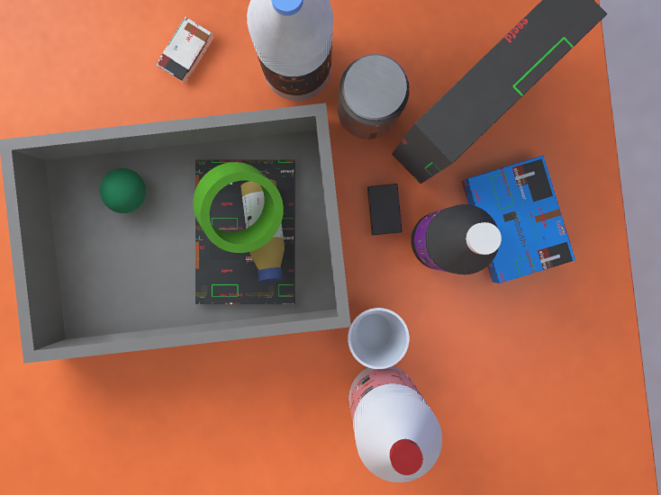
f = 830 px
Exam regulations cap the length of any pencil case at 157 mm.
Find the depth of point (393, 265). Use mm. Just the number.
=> 1083
